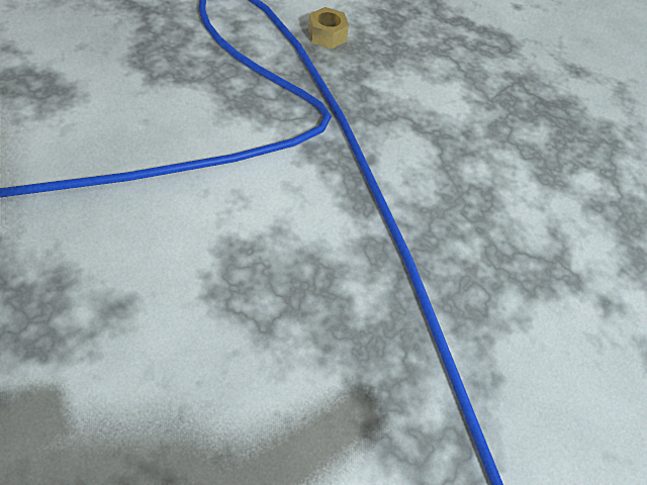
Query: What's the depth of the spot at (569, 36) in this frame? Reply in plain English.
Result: The spot at (569, 36) is at a depth of 30.4cm.
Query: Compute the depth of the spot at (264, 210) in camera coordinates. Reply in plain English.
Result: Seen from the camera, the spot at (264, 210) lies at a depth of 21.5cm.
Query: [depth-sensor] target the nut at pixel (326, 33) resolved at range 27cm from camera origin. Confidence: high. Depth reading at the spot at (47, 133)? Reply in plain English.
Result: Along the camera's viewing axis, the spot at (47, 133) is 22.6cm out.
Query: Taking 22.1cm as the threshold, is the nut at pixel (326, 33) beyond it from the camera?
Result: yep
